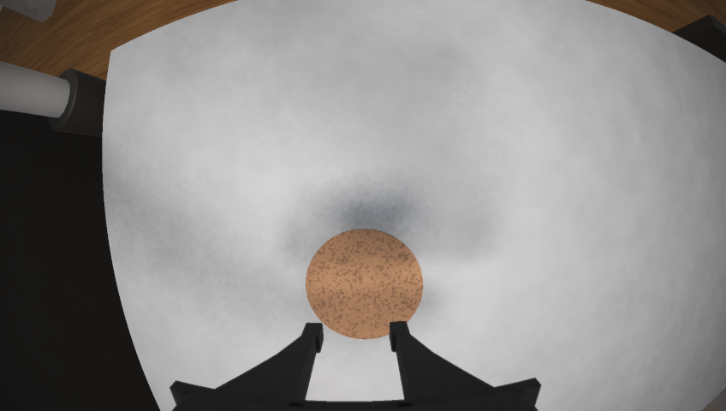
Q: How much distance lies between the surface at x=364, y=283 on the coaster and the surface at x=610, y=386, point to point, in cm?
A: Approx. 39.2 cm.
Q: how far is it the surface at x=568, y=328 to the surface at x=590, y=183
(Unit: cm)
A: Approx. 15.8 cm.
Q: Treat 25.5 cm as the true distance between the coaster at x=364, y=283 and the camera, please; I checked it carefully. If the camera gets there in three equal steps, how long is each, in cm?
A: 8.5 cm.
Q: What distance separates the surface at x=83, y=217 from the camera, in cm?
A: Approx. 37.5 cm.
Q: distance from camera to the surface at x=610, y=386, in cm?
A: Approx. 25.9 cm.
